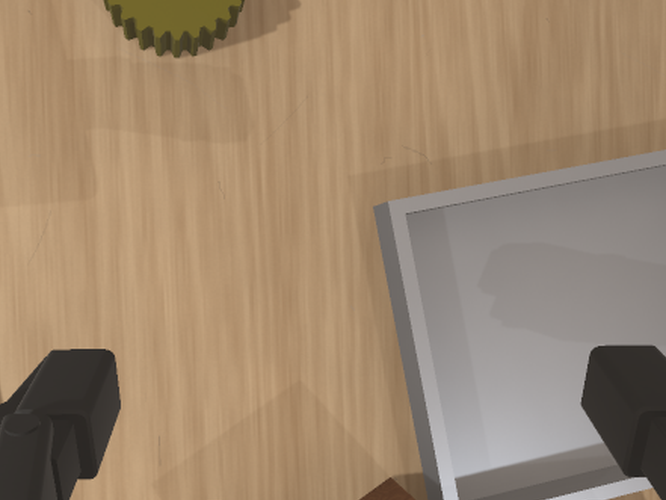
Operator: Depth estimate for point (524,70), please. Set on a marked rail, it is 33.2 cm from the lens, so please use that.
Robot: 33.2 cm
